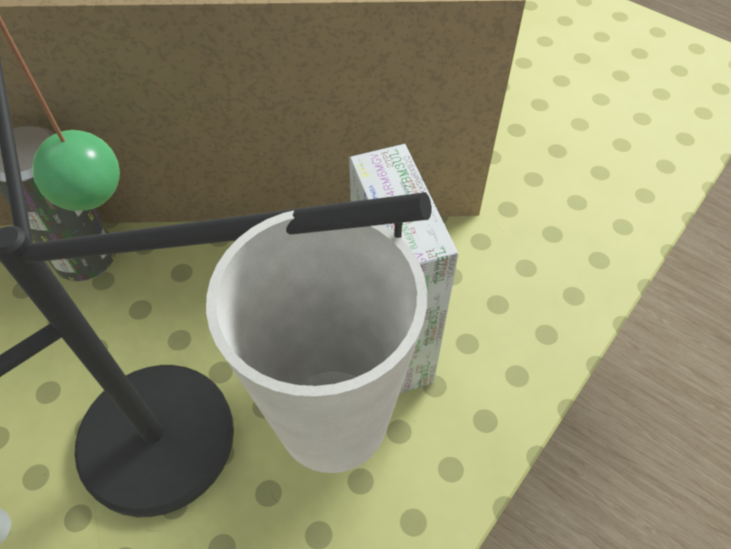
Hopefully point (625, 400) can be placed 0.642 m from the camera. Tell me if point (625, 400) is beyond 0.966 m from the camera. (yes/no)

Yes.

